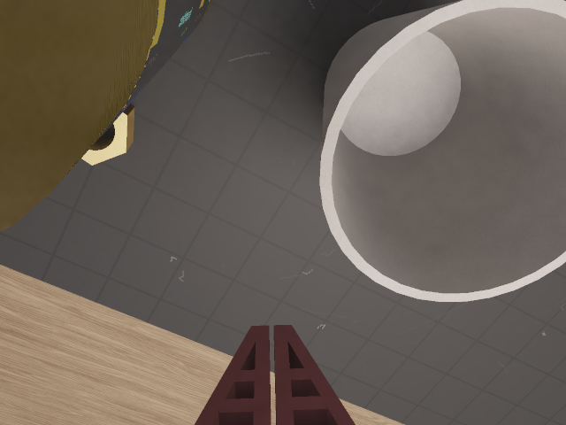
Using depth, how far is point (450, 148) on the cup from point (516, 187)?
about 0.041 m
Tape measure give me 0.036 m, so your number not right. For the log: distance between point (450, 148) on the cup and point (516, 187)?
0.036 m
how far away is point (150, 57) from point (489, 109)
about 0.13 m
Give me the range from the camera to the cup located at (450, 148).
about 0.177 m
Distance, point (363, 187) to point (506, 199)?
about 0.042 m
